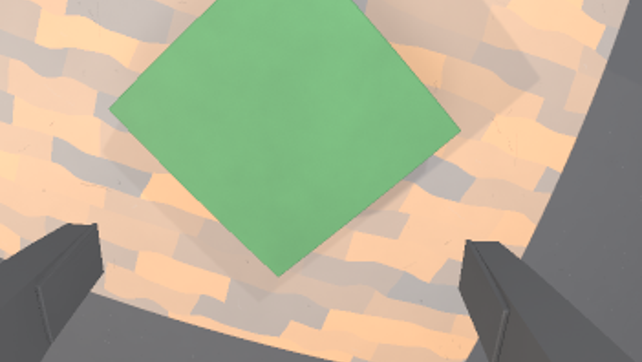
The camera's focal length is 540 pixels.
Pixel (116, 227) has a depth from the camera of 42.7 cm.
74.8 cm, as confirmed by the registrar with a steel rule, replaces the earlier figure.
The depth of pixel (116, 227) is 74.8 cm.
